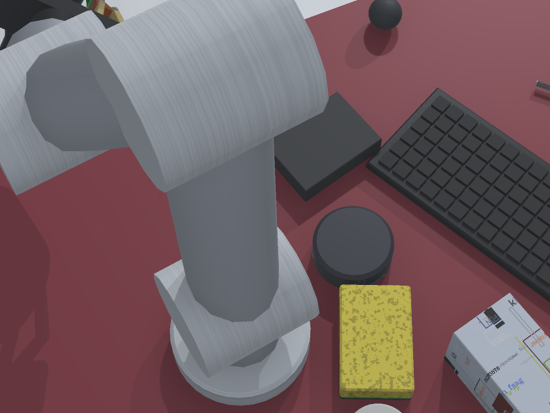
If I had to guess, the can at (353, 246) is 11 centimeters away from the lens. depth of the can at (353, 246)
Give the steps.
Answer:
Real size ~ 8.5 cm
Edge pixels: (312, 249), (393, 242)
Size in pixels = sqrt((393 - 312)**2 + (249 - 242)**2) = 81 px
Focal length ~ 1090 px
Distance from the camera = focal length * real size / size in pixels = 1090 * 8.5 / 81 = 114.4 cm
